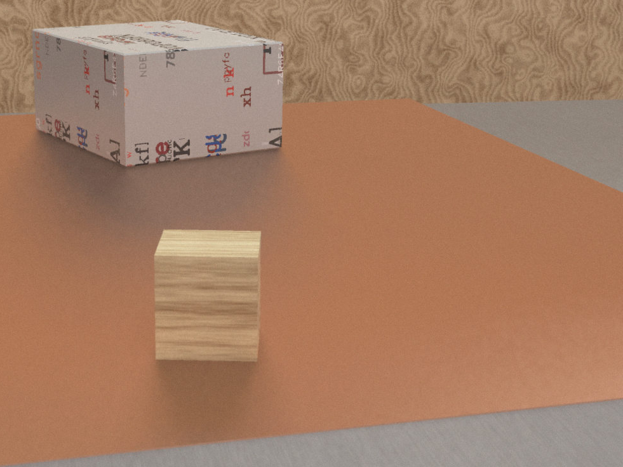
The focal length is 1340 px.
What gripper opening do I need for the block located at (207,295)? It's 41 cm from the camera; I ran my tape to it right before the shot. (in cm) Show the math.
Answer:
Depth = 41.0 cm (as stated)
Endpoints: (155, 294), (260, 296)
Size in pixels = √((260 − 155)² + (296 − 294)²) = 105 px
Physical size = depth × size in pixels ÷ focal length = 41.0 × 105 ÷ 1340 = 3.2 cm
